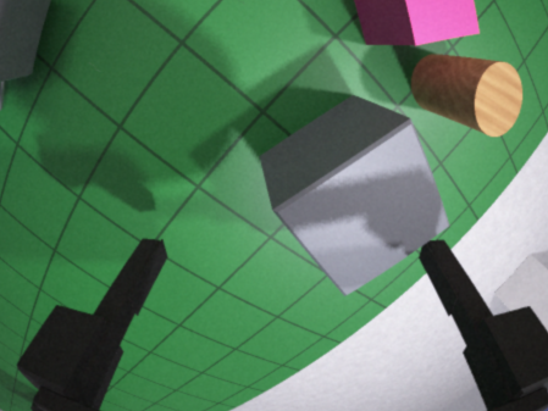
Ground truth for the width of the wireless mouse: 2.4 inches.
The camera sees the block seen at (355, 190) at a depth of 3 inches.
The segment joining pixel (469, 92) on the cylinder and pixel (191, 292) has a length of 6 inches.
